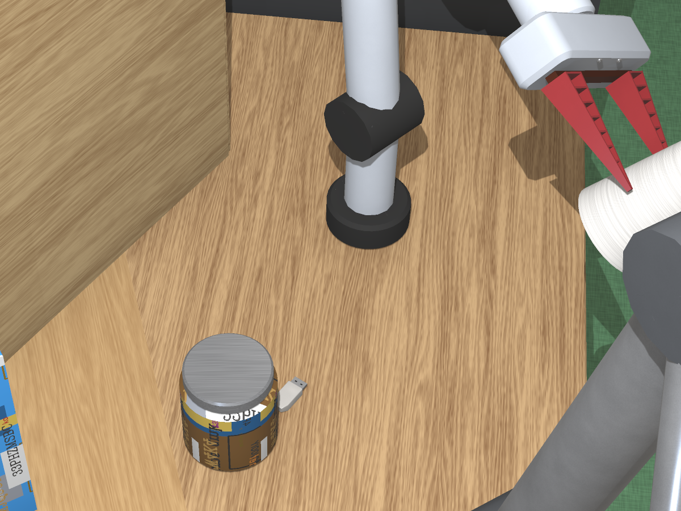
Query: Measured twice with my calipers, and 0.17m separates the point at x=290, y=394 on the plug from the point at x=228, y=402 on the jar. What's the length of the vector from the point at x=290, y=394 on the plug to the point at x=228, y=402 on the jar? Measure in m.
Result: 0.17m
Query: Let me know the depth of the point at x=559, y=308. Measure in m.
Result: roughly 1.98m
